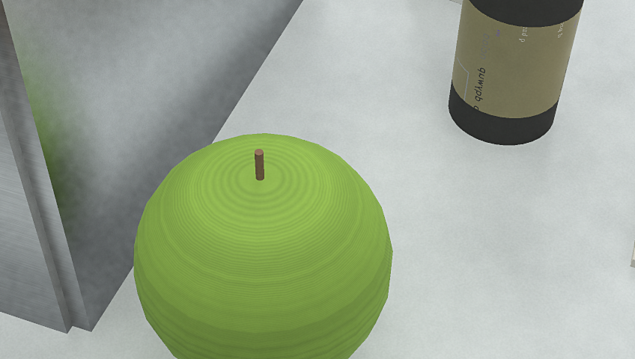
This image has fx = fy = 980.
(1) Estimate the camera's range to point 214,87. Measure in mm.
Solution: 379 mm
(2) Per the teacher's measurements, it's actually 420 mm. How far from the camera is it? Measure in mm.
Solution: 420 mm
